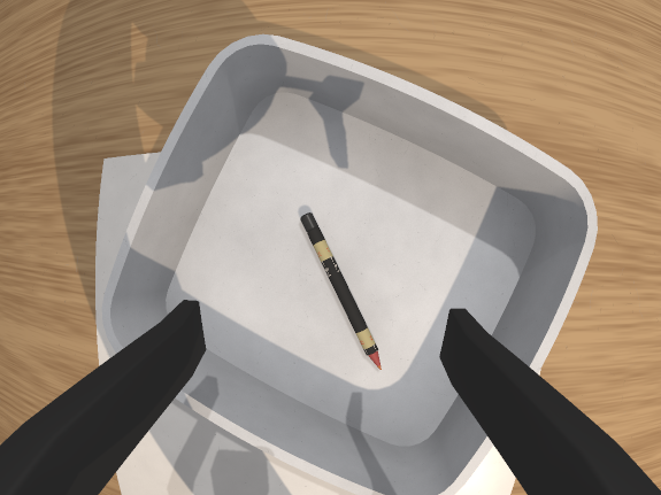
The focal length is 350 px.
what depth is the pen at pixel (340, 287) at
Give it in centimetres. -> ~22.1 cm.
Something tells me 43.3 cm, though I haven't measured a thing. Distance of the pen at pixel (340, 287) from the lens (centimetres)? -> ~22.1 cm.
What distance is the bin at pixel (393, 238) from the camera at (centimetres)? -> ~22.8 cm.
